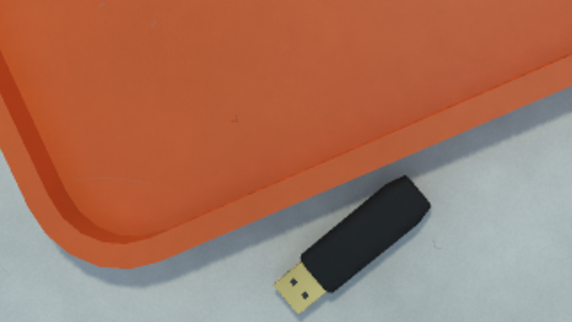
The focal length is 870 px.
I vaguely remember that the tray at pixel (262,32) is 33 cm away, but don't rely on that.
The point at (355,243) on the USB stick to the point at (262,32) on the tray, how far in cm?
6.8 cm
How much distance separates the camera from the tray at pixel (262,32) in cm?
25.7 cm
